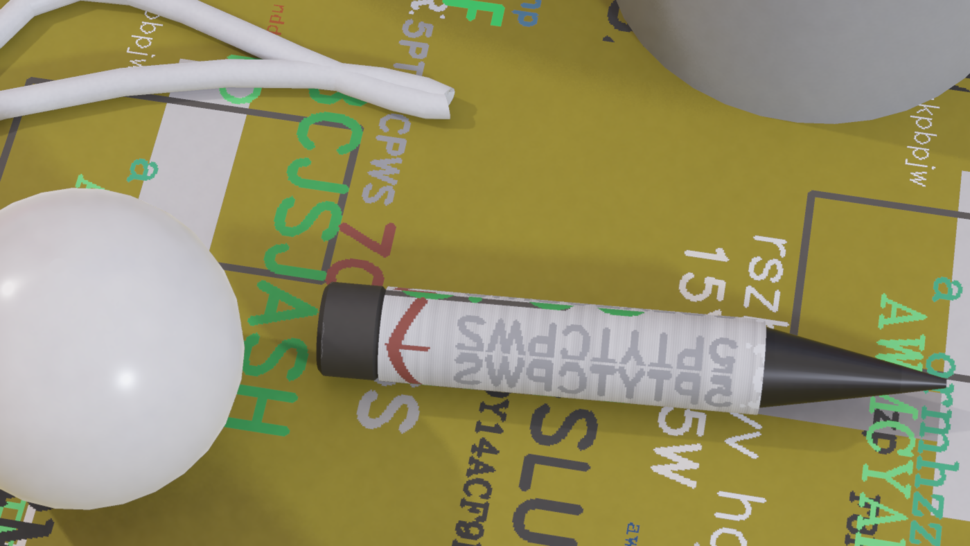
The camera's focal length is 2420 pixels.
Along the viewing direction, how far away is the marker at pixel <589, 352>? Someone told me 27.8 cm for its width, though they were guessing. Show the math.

Actual size ≈ 1.7 cm
Opposite edges: (627, 402), (636, 308)
Size in pixels = √((636 − 627)² + (402 − 308)²) = 94 px
Distance = focal length × actual size / size in pixels = 2420 × 1.7 / 94 = 43.8 cm
